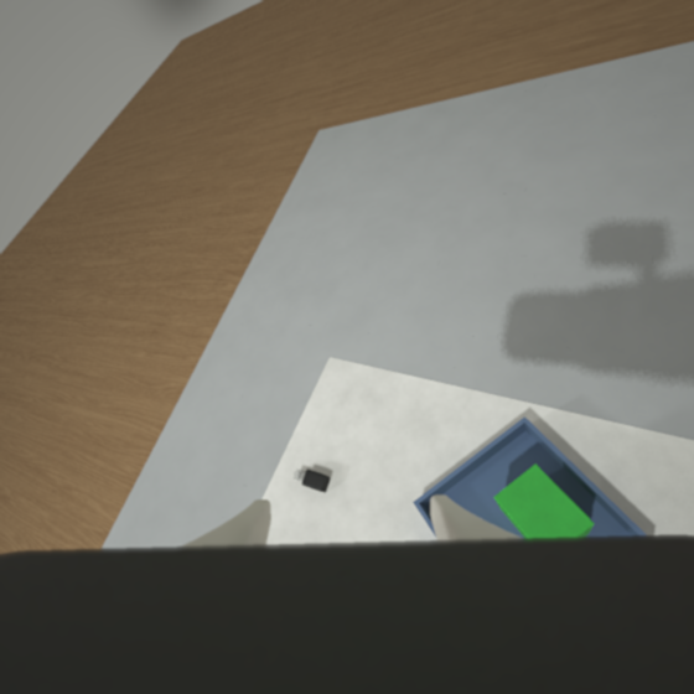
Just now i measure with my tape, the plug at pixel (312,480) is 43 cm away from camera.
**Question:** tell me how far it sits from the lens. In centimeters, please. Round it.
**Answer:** 43 cm

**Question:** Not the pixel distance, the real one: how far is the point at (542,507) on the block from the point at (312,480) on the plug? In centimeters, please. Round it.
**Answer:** 23 cm

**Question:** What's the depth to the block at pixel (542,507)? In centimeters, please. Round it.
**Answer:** 29 cm

